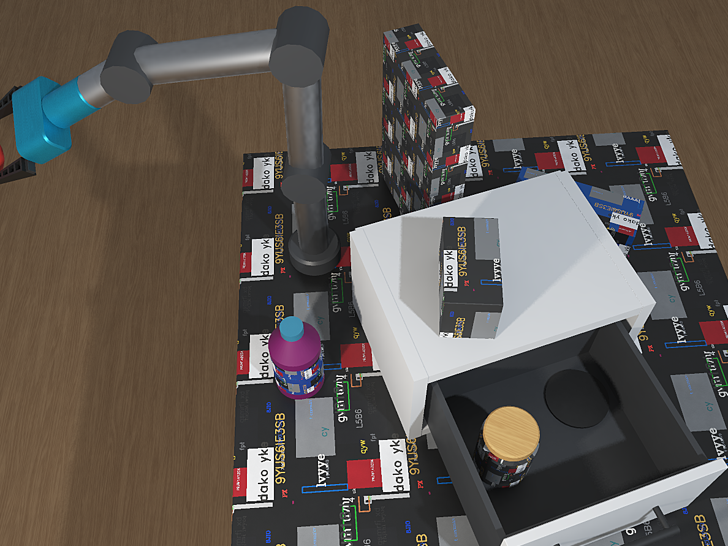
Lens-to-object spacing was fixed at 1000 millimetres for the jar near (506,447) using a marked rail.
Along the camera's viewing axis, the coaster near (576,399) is 1157 millimetres out.
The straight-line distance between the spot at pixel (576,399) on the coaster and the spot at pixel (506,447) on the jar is 210 millimetres.
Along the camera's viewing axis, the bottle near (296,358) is 1099 millimetres out.
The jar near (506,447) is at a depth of 1000 millimetres.
